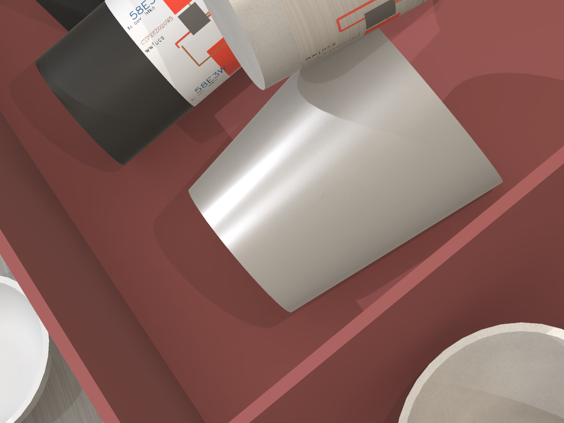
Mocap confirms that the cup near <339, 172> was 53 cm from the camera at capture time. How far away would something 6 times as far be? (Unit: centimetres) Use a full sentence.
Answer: That would be 318 cm.
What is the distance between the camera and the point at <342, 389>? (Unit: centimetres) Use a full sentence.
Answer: The depth of the point at <342, 389> is 48.4 cm.
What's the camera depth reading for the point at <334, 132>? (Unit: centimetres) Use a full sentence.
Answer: The depth at the point at <334, 132> is 53 cm.
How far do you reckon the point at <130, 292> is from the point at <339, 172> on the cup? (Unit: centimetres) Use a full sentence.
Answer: Measured point to point, the point at <339, 172> on the cup and the point at <130, 292> are 12.4 cm apart.
